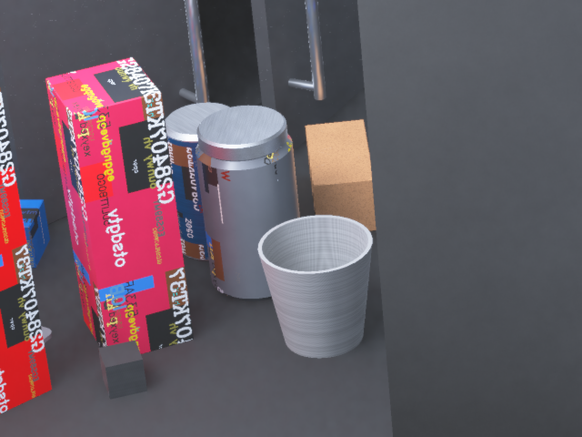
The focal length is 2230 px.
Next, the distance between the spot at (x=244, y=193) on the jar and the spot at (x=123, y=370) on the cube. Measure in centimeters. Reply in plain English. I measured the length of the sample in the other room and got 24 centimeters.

The distance is about 17 centimeters.

